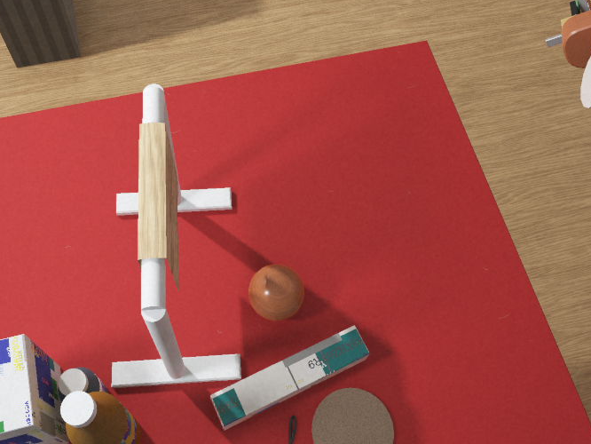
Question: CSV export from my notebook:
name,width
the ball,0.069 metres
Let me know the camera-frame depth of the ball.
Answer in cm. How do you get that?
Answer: Real size ≈ 6.9 cm, as given
Edges: (248, 292), (303, 292)
Size in the image = 303 - 248 = 55 px
Focal length ≈ 700 px
Distance = focal length × real size / size in the image = 700 × 6.9 / 55 = 87.8 cm
